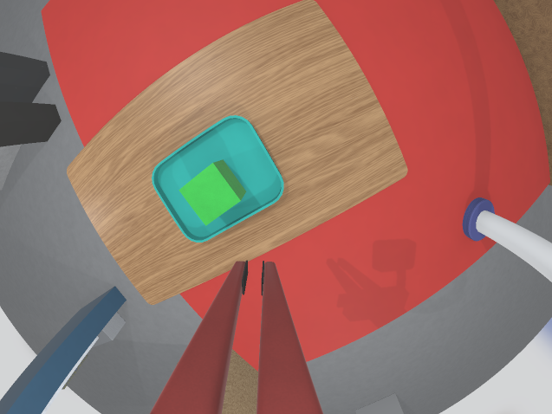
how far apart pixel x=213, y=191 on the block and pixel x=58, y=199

1.646m.

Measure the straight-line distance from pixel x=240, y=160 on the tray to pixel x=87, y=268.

1.667m.

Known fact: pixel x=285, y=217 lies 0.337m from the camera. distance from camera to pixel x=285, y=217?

0.337m.

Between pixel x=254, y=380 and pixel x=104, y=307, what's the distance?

0.993m.

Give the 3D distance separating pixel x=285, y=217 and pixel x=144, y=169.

0.226m.

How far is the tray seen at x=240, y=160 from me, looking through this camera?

0.313m.

